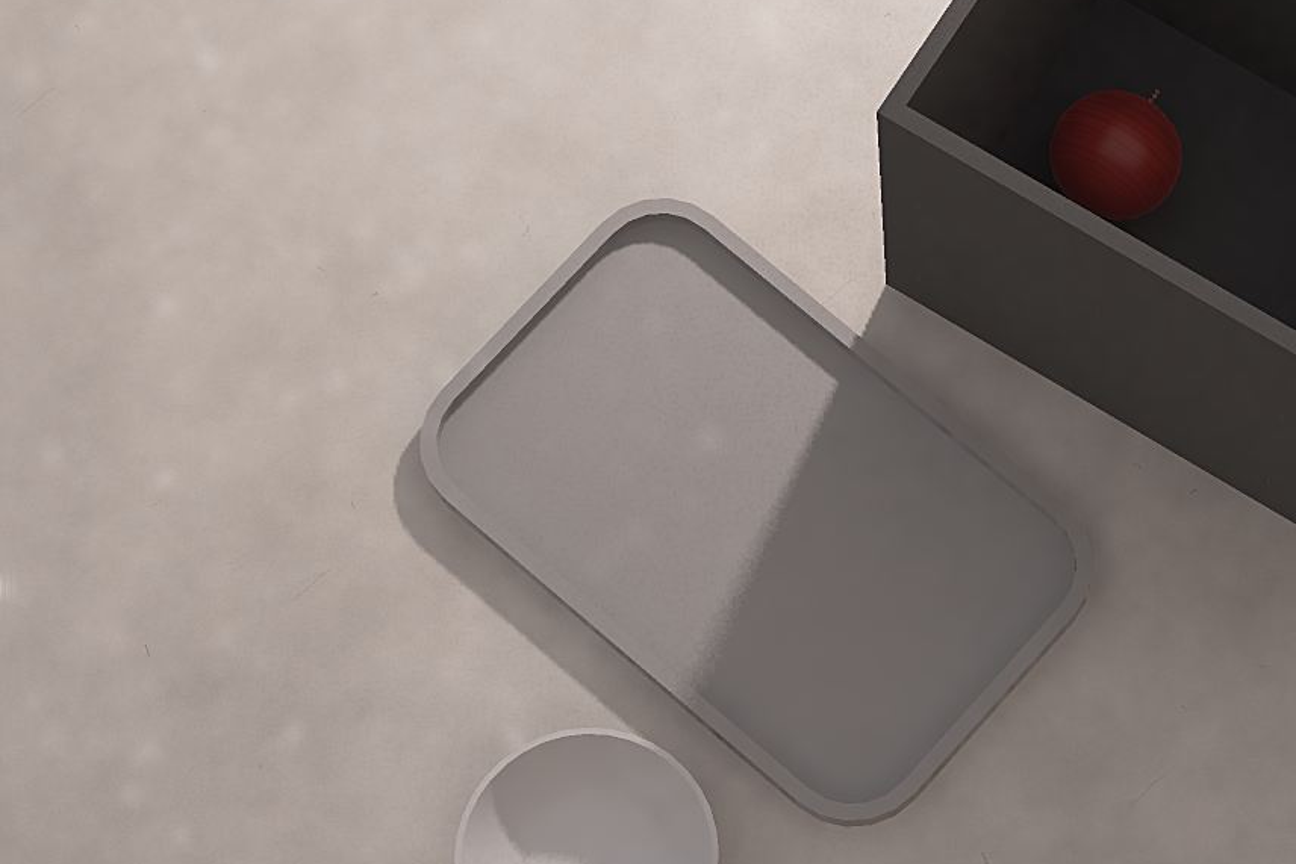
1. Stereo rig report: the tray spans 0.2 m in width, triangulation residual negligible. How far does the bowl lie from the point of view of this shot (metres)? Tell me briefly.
The depth is 2.05 m.
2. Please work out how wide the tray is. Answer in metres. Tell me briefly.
0.2 m, going by the figure you gave.
